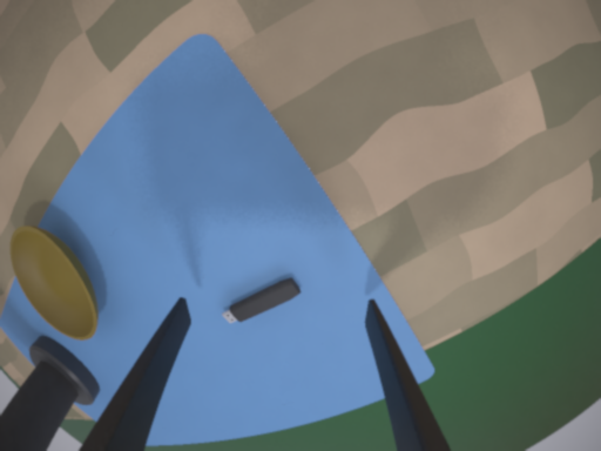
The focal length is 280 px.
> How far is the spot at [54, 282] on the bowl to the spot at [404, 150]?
Around 24.3 cm
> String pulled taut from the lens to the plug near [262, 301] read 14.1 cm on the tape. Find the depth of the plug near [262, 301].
14.1 cm
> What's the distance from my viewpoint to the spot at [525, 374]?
Around 123.7 cm
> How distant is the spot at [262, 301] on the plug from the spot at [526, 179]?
Around 15.7 cm
